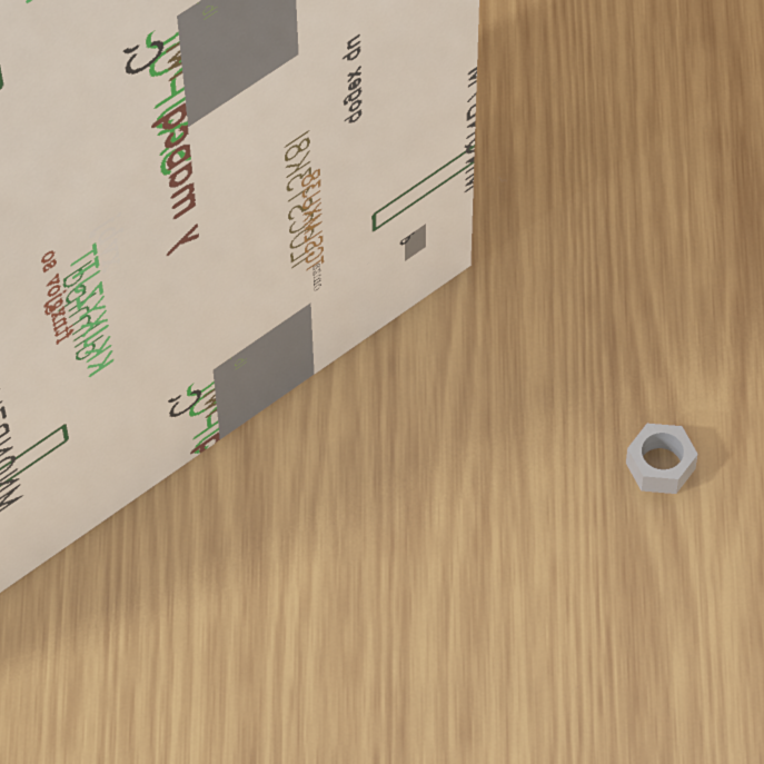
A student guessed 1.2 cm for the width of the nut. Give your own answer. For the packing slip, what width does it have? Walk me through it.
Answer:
Distance: about 70.1 cm
Opposite edges: (627, 455), (696, 461)
Size in pixels = sqrt((696 - 627)^2 + (461 - 455)^2) = 69 px
Focal length: about 3330 px
Actual size = distance * size in pixels / focal length = 70.1 * 69 / 3330 = 1.5 cm
